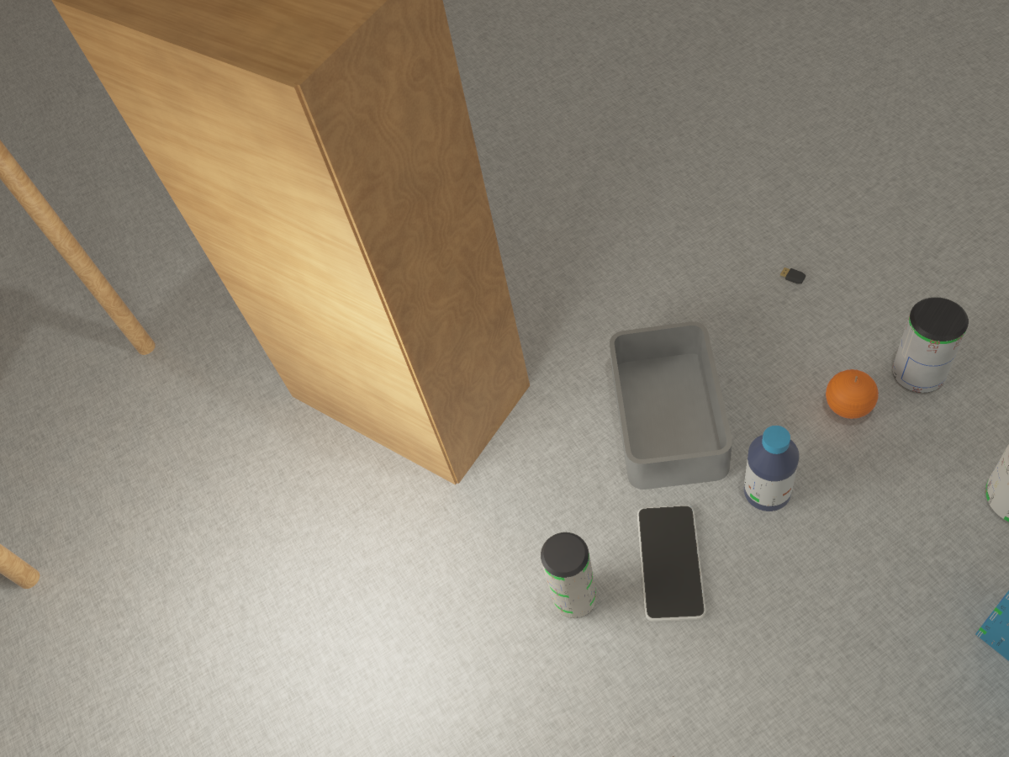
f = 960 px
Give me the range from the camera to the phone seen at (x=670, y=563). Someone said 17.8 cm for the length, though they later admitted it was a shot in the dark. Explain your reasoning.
True size ≈ 14.2 cm
Endpoints: (666, 506), (676, 620)
Size in pixels = sqrt((676 - 666)^2 + (620 - 506)^2) = 114 px
Depth = focal length * true size / size in pixels = 960 * 14.2 / 114 = 119.6 cm
